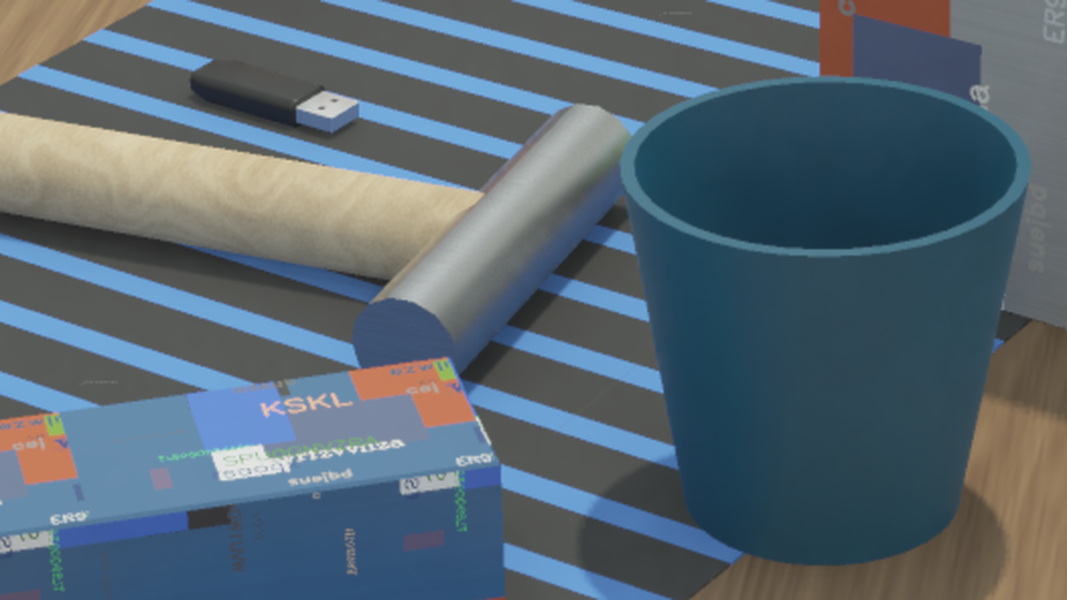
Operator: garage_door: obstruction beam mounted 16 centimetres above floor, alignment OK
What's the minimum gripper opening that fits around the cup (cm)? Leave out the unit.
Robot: 7.3
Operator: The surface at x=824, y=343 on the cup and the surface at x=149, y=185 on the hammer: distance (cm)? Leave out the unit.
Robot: 22.9
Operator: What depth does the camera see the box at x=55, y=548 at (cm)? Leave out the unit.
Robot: 86.4
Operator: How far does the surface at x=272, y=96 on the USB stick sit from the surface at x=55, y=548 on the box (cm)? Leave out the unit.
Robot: 27.2
